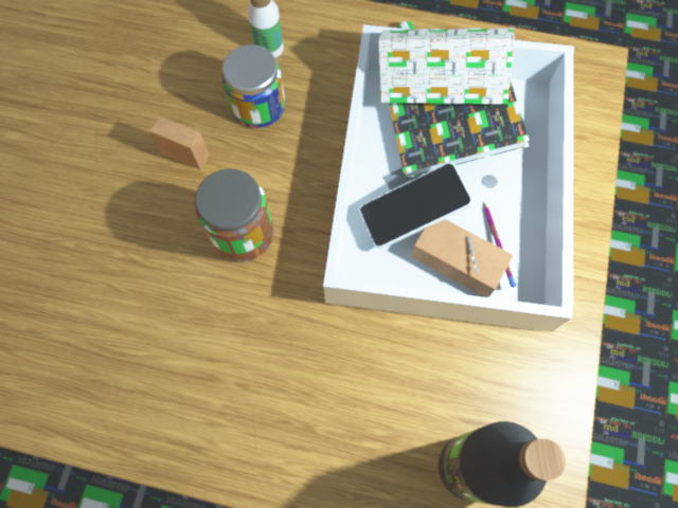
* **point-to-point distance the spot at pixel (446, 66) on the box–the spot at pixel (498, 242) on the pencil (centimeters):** 24
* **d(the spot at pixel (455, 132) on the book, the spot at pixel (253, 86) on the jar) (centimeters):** 28
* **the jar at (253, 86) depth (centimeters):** 82
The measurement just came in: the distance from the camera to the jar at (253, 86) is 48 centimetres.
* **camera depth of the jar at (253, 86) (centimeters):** 48
